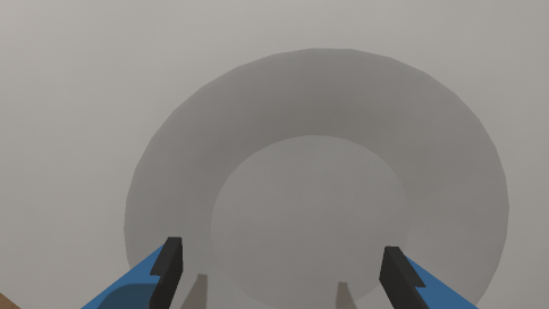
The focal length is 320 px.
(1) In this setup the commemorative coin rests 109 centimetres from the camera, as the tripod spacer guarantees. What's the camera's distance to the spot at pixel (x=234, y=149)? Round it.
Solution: approximately 17 centimetres
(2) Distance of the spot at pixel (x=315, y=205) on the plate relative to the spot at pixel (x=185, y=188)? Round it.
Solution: approximately 7 centimetres
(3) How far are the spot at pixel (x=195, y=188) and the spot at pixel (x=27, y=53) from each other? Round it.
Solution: approximately 11 centimetres
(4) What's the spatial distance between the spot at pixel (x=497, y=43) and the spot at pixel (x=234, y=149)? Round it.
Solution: approximately 15 centimetres
